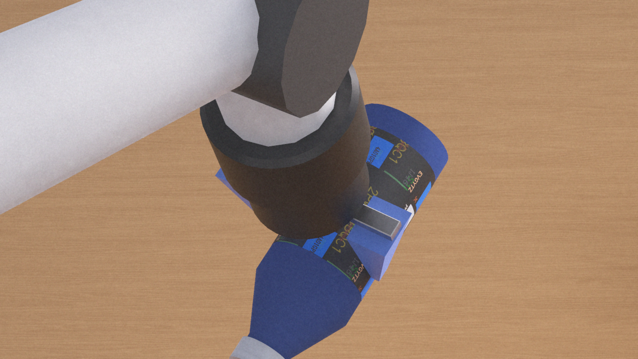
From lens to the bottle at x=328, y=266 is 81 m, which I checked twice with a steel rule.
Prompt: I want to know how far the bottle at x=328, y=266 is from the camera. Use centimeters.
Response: Roughly 81 cm. The 81 m figure must have the wrong number or unit.

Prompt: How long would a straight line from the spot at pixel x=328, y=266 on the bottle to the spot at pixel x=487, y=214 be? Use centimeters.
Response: 171 cm

